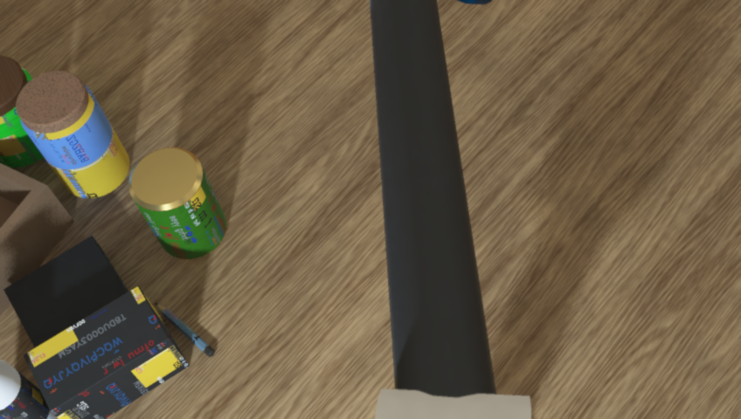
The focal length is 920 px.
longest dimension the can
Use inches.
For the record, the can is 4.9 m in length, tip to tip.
About 4.9 in, going by the photo. Is 4.9 m a typo?
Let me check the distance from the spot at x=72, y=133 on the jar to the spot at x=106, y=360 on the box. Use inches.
9.3 in
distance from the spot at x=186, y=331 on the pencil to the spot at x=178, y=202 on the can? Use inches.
5.3 in
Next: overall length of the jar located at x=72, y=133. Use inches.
5.9 in
